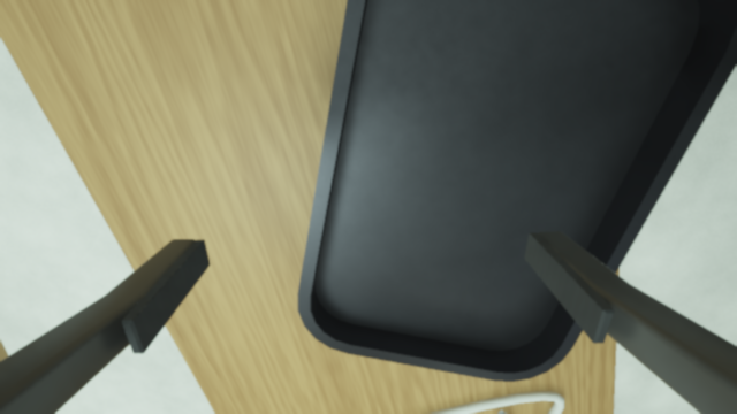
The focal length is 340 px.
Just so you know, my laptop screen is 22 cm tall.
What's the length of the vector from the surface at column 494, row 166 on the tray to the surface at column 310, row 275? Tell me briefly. roughly 11.7 cm
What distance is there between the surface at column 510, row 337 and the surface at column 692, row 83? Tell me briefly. 16.9 cm
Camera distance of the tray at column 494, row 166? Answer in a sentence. I'd say 18.5 cm.
